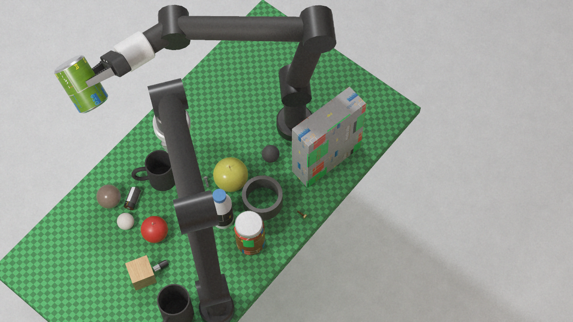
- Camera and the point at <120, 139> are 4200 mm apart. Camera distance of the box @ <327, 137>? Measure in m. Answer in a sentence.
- Seen from the camera, the box @ <327, 137> lies at a depth of 2.89 meters.
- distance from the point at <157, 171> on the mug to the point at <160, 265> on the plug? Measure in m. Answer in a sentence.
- The segment joining the point at <157, 171> on the mug and the point at <160, 265> on the plug has a length of 0.32 meters.
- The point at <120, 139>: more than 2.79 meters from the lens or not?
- yes
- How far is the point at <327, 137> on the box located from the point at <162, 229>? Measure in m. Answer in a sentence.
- In the real scene, the point at <327, 137> on the box and the point at <162, 229> are separated by 0.56 meters, point to point.
